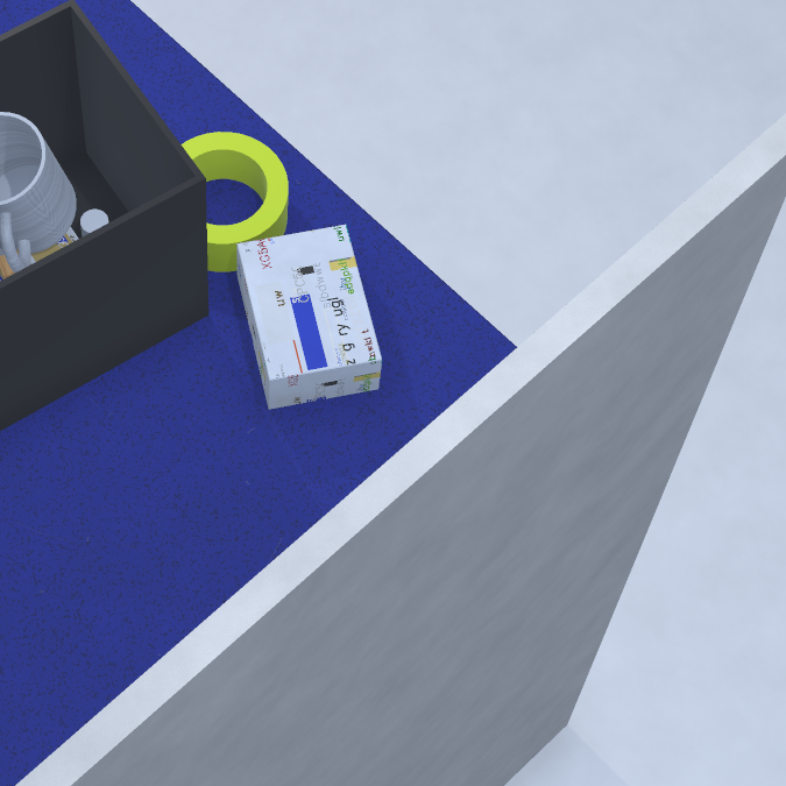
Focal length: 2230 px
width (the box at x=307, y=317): 0.3 feet
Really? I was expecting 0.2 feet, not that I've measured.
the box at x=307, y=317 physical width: 0.3 feet
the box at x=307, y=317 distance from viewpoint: 6 feet
